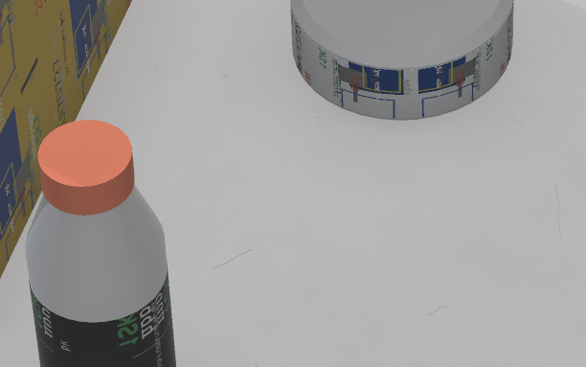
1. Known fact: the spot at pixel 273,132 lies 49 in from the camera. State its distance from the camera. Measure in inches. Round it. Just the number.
49
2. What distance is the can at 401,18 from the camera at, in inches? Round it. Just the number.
49
